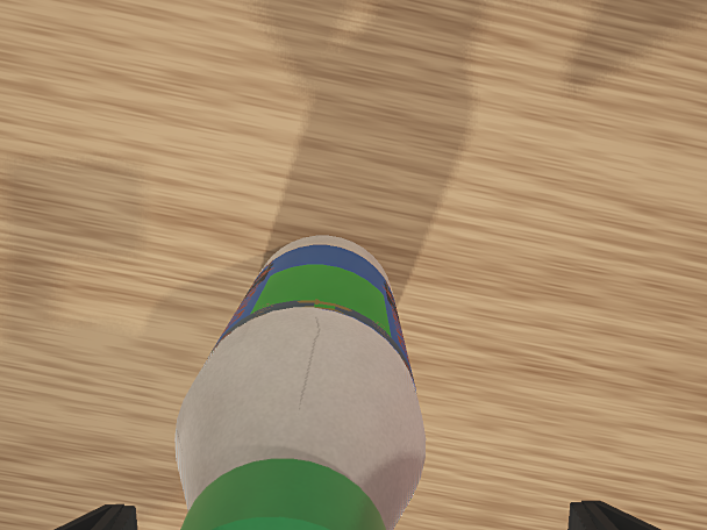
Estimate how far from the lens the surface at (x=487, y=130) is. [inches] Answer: approximately 7.7in
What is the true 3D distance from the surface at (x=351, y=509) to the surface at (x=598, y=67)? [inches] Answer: approximately 6.5in
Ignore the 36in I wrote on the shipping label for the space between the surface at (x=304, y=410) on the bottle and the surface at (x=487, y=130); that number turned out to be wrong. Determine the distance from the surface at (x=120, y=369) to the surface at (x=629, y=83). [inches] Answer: approximately 7.6in
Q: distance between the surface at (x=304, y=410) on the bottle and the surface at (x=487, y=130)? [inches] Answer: approximately 5.1in
